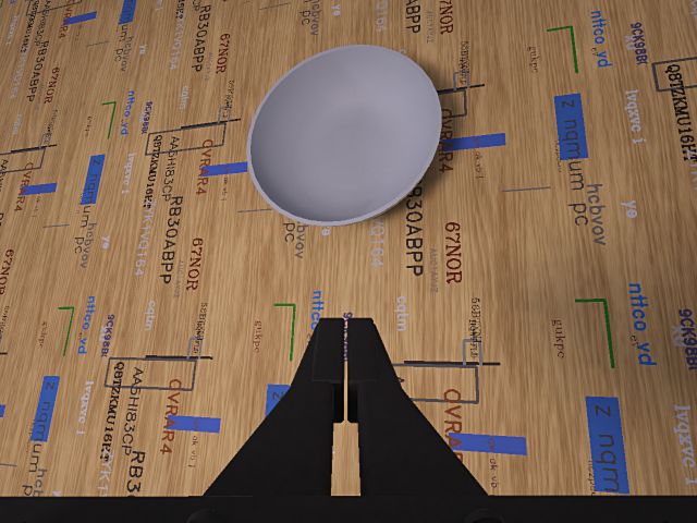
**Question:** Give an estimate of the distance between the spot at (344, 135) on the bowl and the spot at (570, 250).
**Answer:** Estimated: 18.2 centimeters.

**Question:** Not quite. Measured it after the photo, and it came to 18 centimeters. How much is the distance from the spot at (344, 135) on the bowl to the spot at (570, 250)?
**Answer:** It comes to 18 centimeters.

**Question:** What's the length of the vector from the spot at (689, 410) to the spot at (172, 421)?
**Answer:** I get 32.5 centimeters.

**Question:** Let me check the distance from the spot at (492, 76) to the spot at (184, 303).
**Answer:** It comes to 28.9 centimeters.

